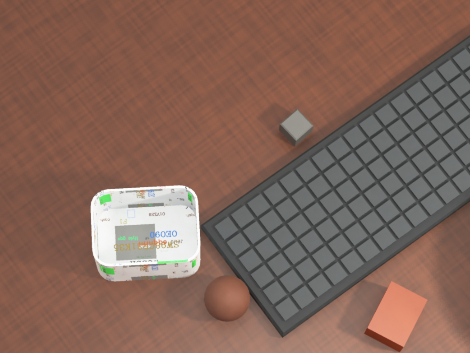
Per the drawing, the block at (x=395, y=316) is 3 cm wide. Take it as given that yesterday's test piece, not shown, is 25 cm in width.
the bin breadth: 8 cm.
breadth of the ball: 3 cm.
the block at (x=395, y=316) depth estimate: 118 cm.
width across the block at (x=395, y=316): 3 cm.
